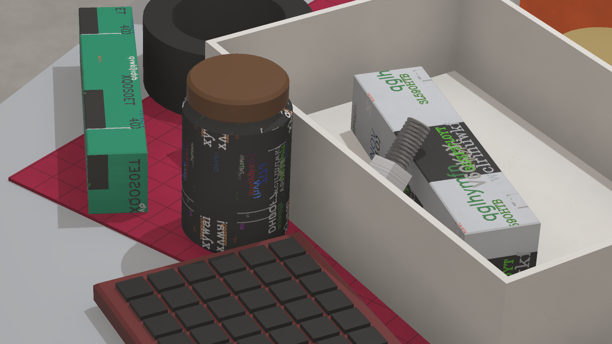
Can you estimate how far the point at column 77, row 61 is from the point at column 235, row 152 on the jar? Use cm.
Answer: 27.4 cm
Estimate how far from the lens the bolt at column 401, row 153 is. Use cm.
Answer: 117.4 cm
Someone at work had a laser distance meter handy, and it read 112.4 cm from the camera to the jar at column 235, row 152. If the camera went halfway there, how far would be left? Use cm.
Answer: 56.2 cm
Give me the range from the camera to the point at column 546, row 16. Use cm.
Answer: 262.3 cm
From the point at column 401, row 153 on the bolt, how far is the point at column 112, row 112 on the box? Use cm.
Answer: 18.1 cm
